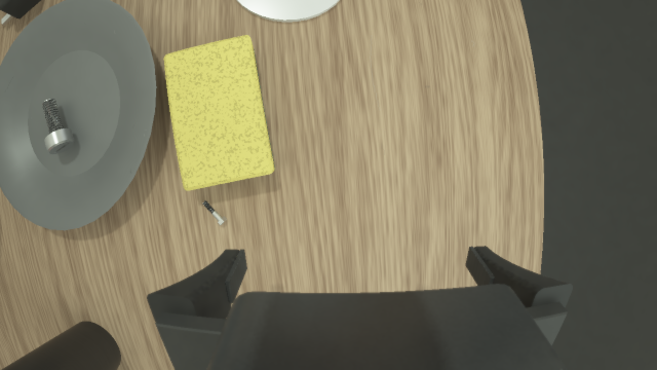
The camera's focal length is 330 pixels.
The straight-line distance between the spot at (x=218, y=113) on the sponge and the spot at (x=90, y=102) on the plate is 10.9 cm.
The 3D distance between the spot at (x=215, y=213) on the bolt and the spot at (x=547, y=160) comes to 127 cm.
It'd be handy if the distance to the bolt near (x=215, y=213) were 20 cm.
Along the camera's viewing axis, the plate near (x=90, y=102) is 19.1 cm out.
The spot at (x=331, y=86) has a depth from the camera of 21.6 cm.
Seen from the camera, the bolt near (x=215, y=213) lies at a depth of 20.8 cm.
